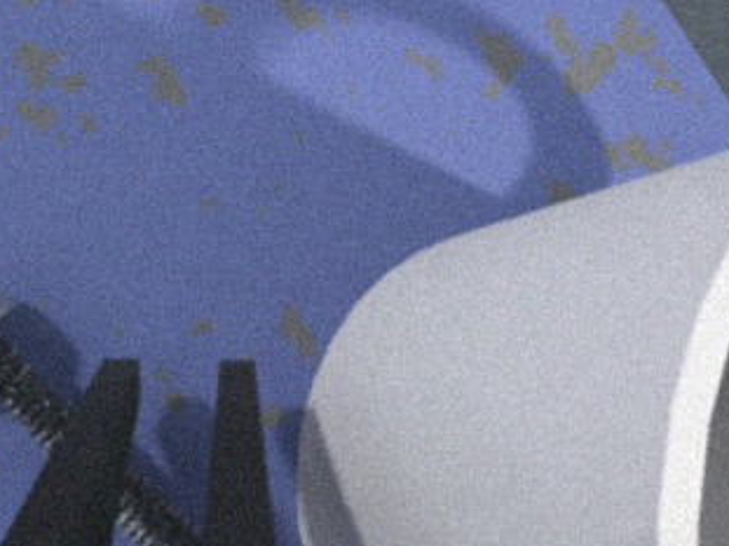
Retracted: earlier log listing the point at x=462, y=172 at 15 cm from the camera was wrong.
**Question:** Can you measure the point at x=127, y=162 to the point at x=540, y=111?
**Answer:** 8 cm.

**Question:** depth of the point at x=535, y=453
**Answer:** 7.3 cm.

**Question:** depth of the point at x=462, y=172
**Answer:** 14.9 cm.

